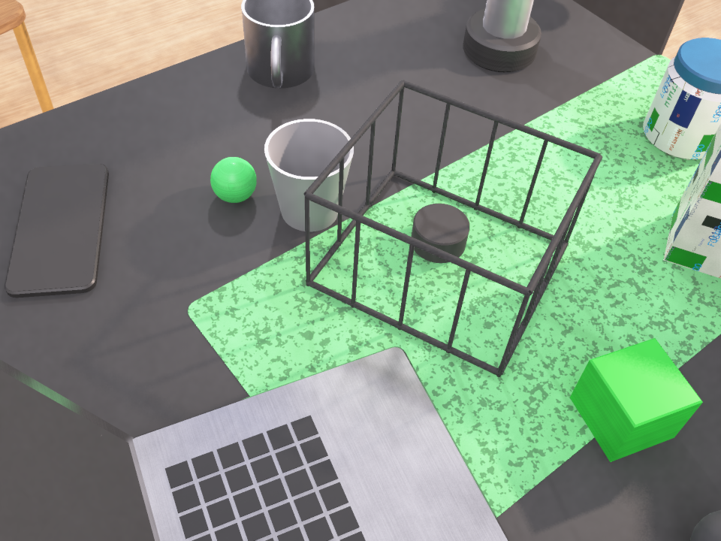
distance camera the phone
It's about 67.9 centimetres away.
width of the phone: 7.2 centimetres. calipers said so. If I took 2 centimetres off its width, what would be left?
That comes to 5.2 centimetres.
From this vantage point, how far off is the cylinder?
Depth: 62.3 centimetres.
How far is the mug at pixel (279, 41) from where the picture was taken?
The camera is 71.4 centimetres from the mug at pixel (279, 41).
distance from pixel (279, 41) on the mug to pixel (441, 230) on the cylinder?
It comes to 25 centimetres.
